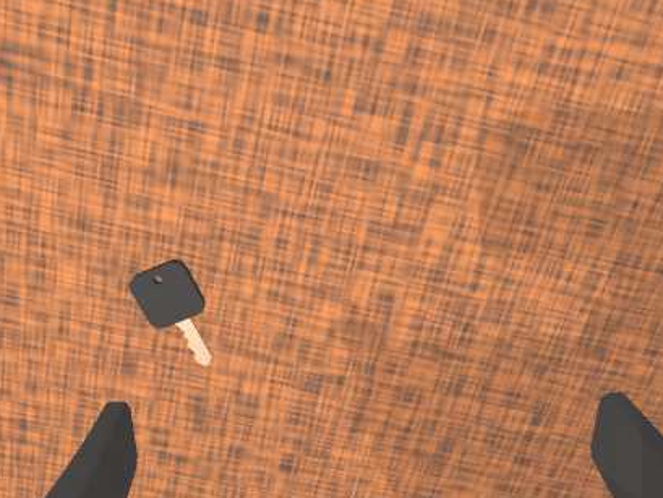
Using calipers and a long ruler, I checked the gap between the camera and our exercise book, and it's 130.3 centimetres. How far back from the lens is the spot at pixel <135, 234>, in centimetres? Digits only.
29
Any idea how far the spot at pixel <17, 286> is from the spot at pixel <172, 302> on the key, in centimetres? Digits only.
7.1
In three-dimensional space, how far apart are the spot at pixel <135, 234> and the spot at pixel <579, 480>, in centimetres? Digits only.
24.9
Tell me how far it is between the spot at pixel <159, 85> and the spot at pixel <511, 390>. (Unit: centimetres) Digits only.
20.9
